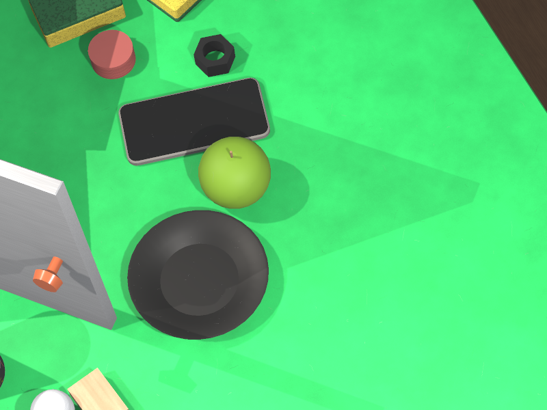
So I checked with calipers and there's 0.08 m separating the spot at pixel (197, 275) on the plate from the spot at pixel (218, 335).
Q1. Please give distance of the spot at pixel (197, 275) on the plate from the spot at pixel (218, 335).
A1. 0.08 m

